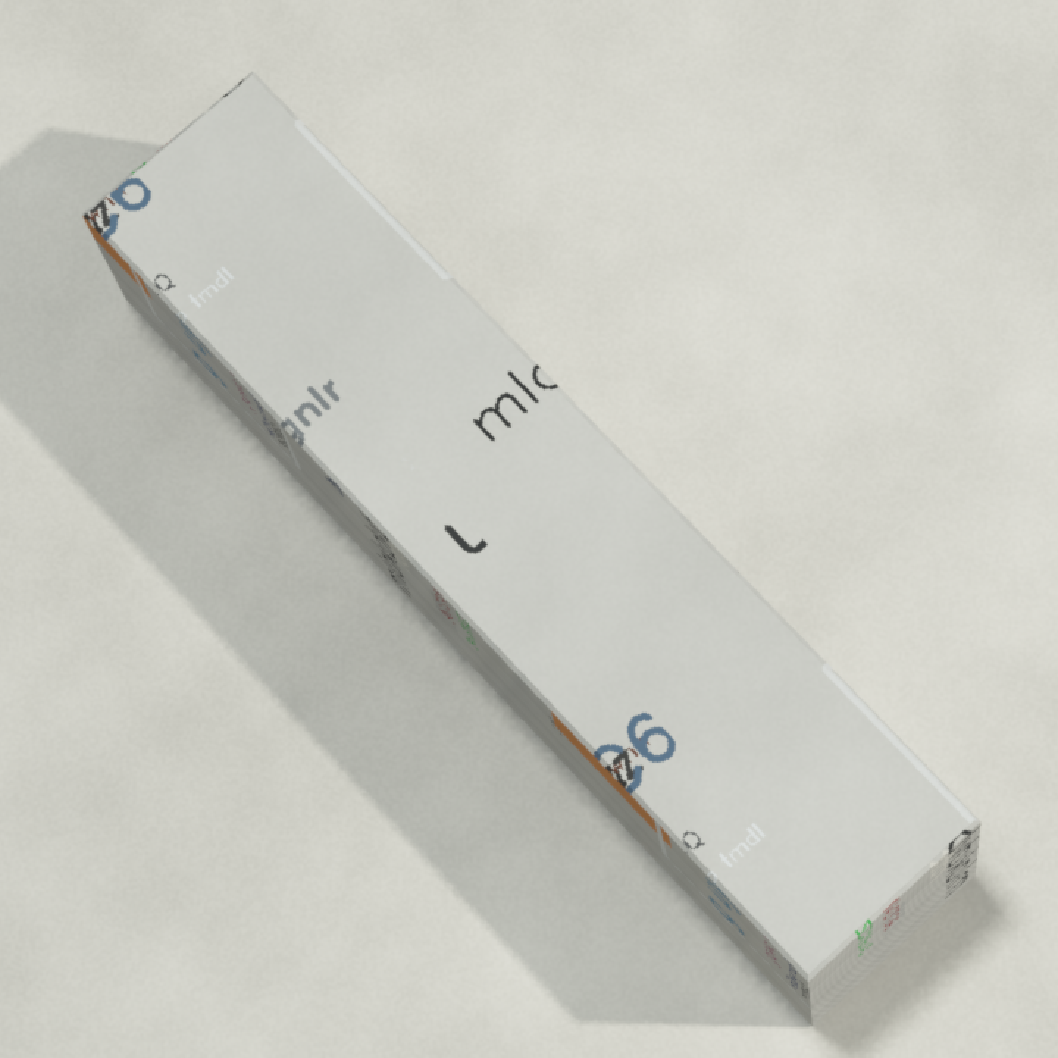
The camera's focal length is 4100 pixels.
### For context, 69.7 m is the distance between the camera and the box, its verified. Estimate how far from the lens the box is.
About 69.7 centimeters, going by the photo. Is 69.7 m a typo?

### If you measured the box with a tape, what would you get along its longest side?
18.9 centimeters.

